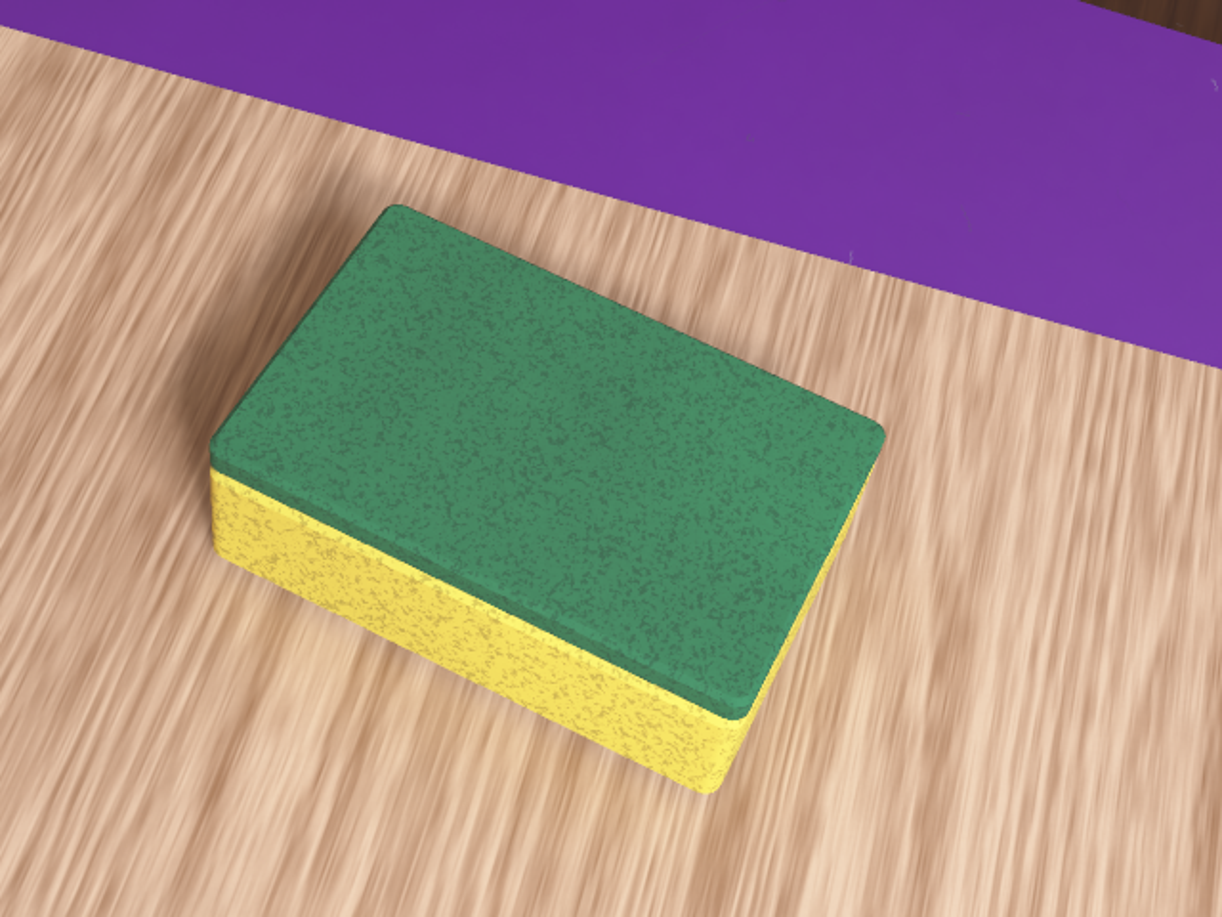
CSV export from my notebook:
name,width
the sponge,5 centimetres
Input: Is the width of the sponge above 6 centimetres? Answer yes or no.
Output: no
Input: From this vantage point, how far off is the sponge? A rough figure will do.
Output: around 25 centimetres
